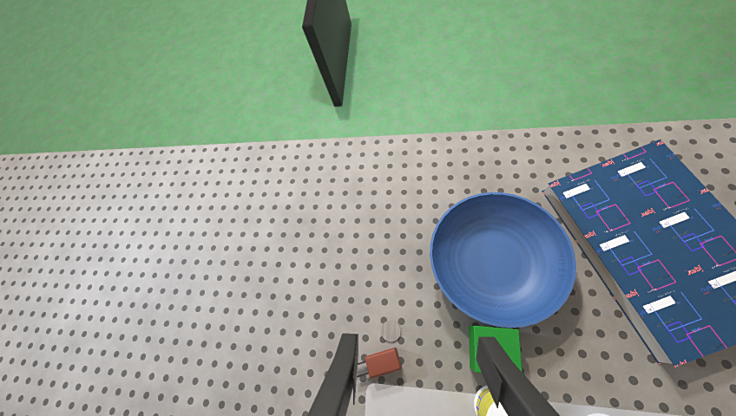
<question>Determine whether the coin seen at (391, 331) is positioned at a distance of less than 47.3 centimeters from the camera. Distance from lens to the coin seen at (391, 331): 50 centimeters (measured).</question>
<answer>No</answer>
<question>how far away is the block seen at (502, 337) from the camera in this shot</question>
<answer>42 centimeters</answer>
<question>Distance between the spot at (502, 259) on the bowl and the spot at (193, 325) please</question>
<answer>56.9 centimeters</answer>
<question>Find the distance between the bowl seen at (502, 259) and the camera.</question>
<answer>50.9 centimeters</answer>
